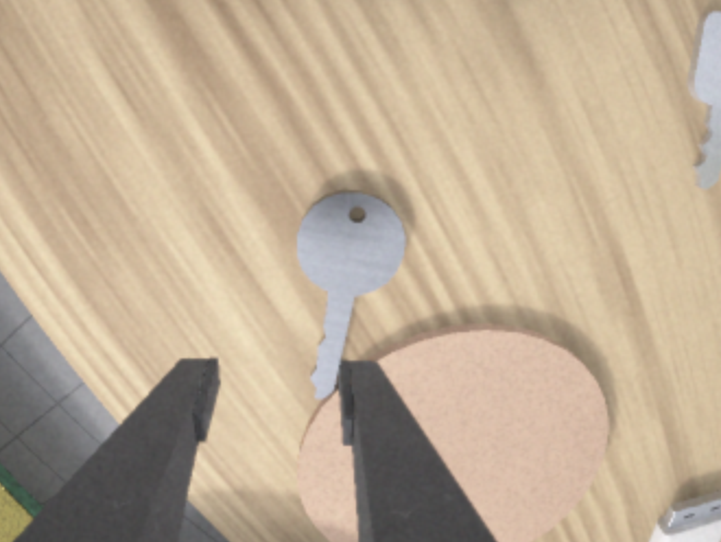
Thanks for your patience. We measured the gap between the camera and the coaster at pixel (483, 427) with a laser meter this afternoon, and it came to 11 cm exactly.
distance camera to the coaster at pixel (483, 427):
11 cm
